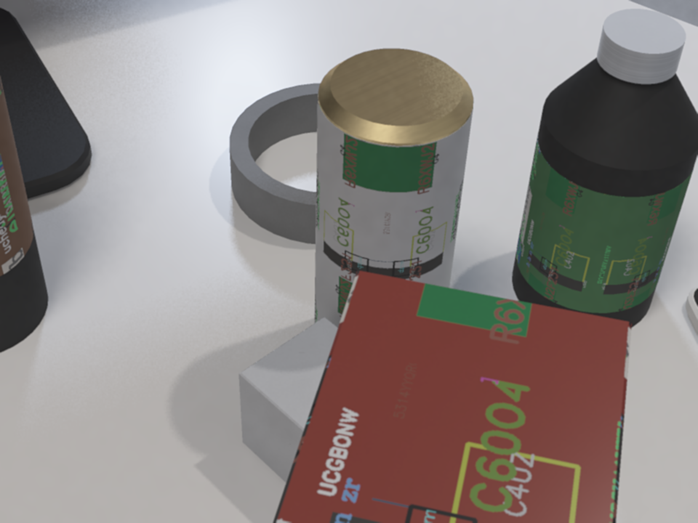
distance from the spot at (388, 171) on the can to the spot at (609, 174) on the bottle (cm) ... 10
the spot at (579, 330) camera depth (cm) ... 25
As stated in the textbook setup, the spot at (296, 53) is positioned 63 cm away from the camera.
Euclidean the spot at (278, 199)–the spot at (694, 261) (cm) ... 19
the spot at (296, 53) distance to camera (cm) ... 63
